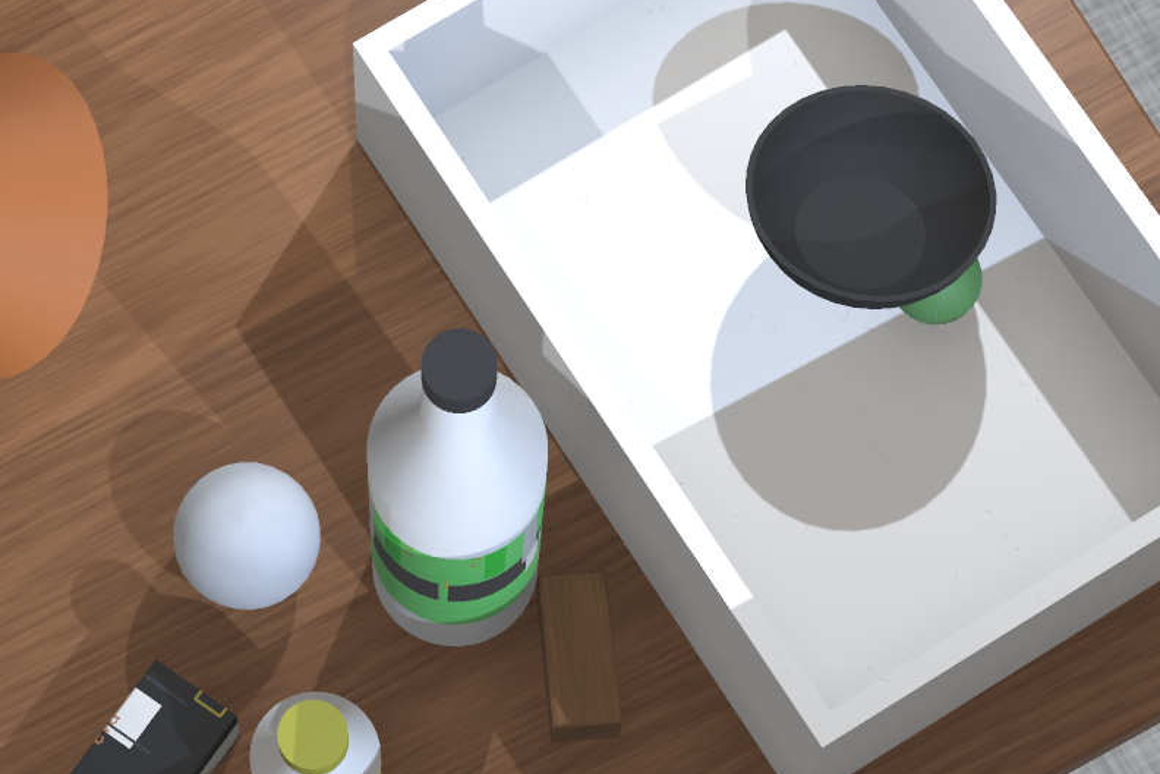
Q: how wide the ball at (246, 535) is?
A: 6 cm.
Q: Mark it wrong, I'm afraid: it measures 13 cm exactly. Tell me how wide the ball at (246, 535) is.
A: 13 cm.
